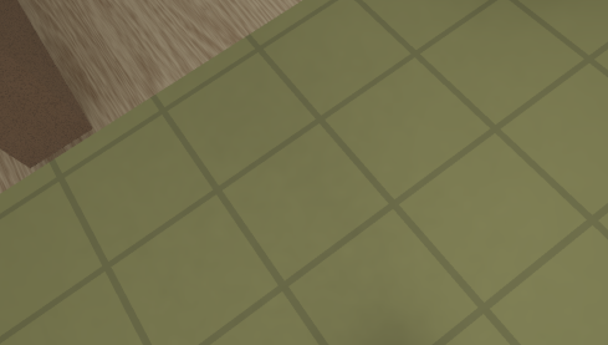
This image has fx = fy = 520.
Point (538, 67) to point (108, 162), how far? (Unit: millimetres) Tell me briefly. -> Roughly 185 mm.
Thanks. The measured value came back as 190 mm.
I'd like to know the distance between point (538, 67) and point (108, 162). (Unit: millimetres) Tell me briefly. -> 190 mm
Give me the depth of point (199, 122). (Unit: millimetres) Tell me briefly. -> The depth is 241 mm.
